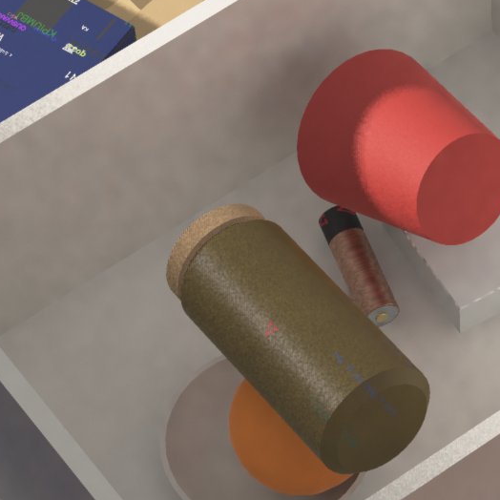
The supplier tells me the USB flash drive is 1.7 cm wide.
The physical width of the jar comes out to 6 cm.
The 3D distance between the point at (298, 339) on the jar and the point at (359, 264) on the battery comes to 18 cm.
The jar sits 188 cm from the camera.
